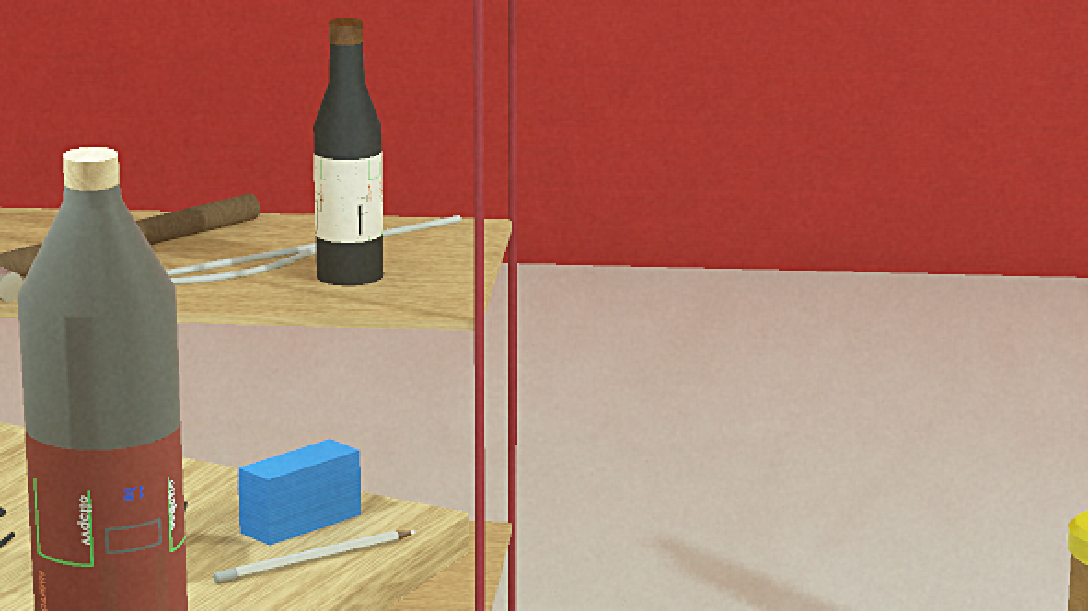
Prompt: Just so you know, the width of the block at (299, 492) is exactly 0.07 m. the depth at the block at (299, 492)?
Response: 2.97 m

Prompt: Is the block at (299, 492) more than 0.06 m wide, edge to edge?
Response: yes

